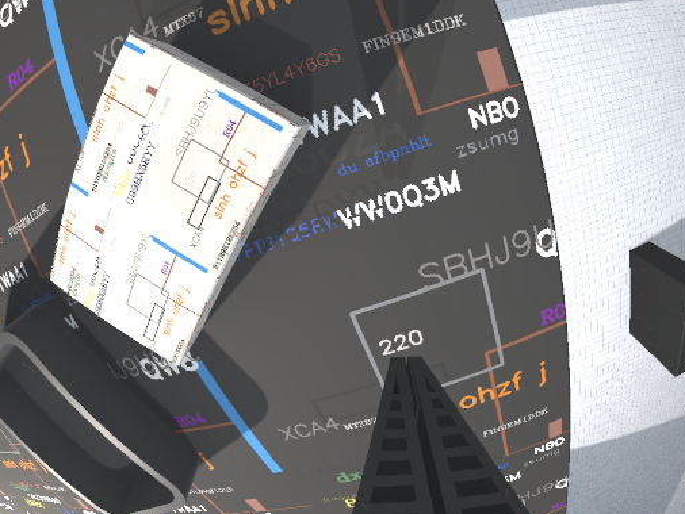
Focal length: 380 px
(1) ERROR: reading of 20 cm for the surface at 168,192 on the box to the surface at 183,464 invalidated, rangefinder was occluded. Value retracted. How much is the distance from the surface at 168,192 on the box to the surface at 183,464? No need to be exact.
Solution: Around 18 cm.
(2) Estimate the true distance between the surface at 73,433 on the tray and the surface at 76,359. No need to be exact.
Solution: Around 11 cm.
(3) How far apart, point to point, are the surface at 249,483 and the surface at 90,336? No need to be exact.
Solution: Around 15 cm.
